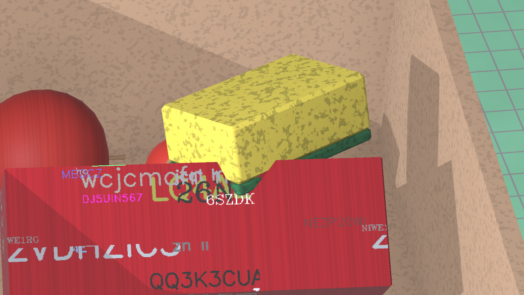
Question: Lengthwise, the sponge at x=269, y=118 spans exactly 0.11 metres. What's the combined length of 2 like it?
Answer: 0.22 metres

